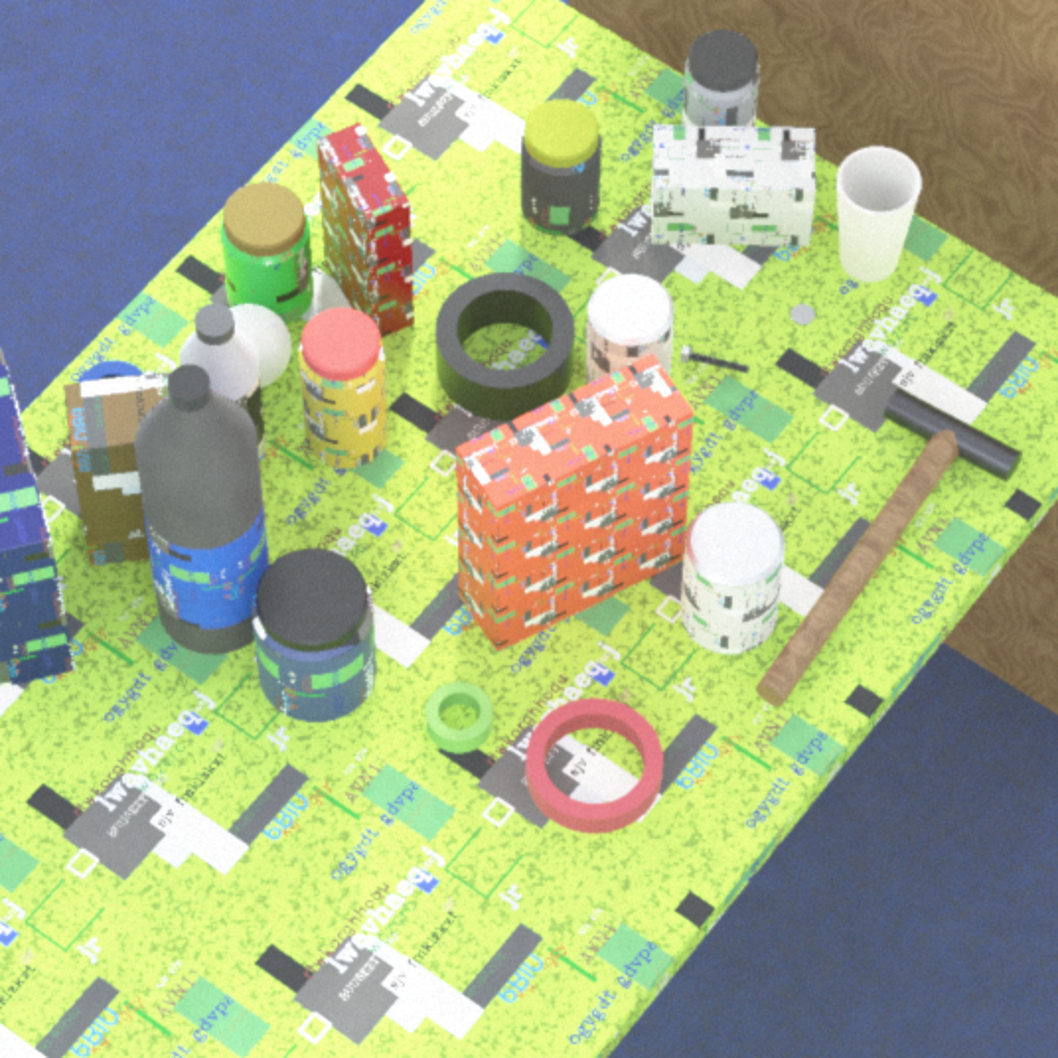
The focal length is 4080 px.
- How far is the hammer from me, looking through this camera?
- approx. 3.15 meters
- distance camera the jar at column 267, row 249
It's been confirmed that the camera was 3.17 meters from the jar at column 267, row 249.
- 3.17 meters
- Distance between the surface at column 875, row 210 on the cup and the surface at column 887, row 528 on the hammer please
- approx. 0.29 meters
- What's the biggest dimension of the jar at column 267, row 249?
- approx. 0.1 meters
